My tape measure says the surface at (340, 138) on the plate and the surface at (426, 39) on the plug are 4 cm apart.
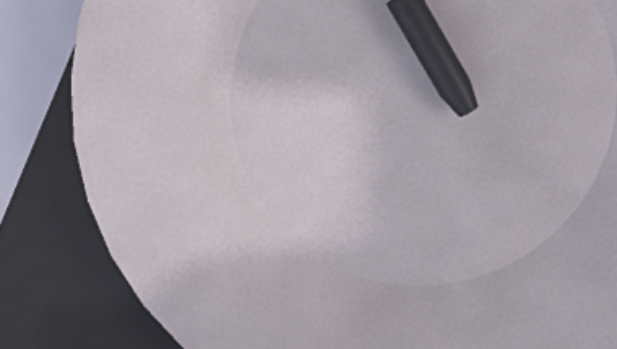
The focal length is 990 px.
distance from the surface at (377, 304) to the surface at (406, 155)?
4.7 cm

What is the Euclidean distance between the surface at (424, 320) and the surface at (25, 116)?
13.6 cm

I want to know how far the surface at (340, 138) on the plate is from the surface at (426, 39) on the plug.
4 cm

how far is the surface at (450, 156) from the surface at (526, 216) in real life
3 cm

